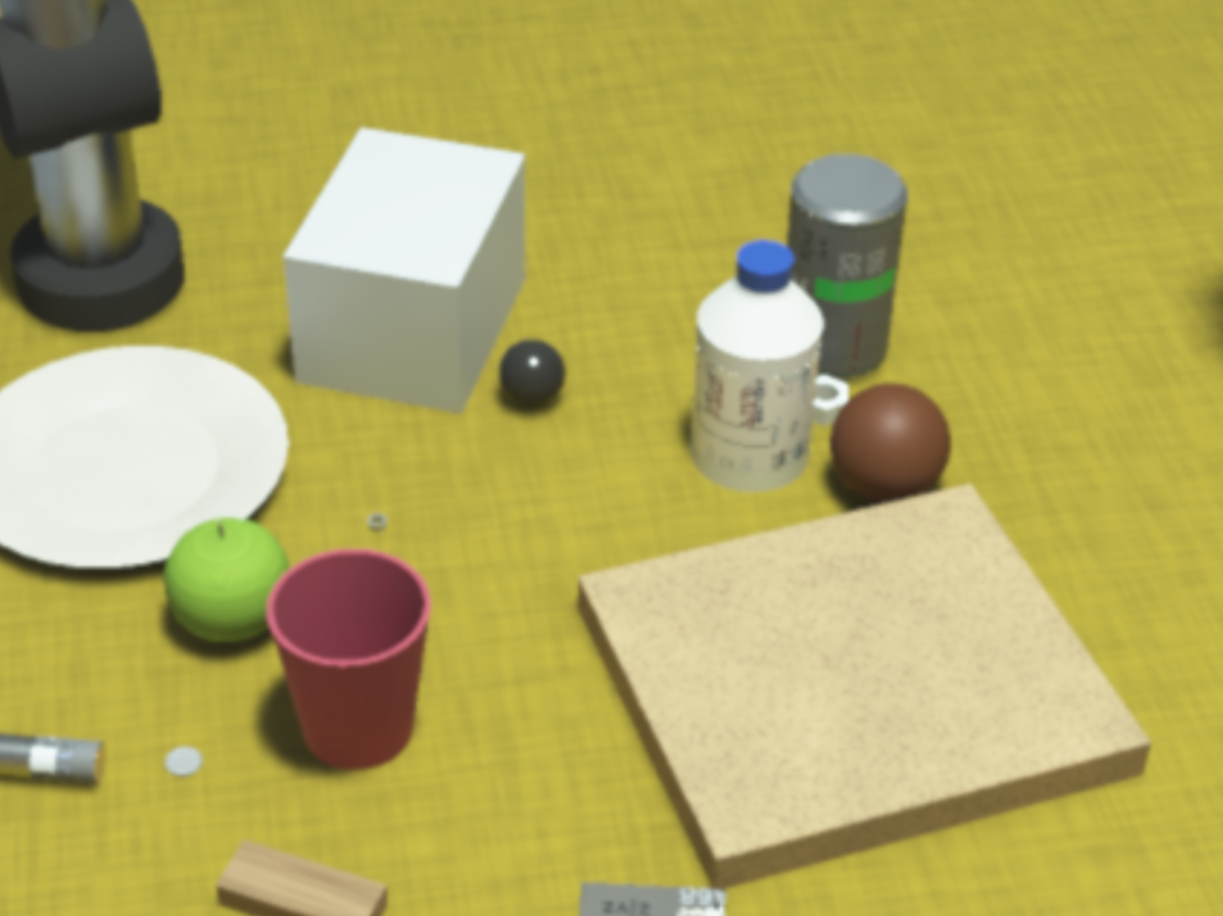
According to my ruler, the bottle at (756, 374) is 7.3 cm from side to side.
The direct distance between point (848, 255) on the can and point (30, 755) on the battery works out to 58.7 cm.
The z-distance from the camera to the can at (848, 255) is 145.6 cm.
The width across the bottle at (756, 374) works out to 7.3 cm.
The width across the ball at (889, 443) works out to 7.1 cm.
